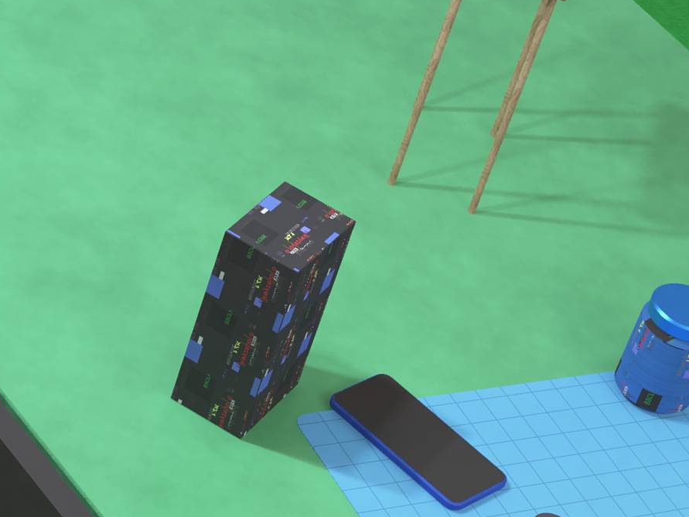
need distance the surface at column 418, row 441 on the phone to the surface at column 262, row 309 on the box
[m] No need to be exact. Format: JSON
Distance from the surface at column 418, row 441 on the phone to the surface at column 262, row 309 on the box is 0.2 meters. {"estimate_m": 0.2}
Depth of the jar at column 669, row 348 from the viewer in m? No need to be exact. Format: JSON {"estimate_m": 2.6}
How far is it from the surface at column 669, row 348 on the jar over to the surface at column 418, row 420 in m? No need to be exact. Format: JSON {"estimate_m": 0.2}
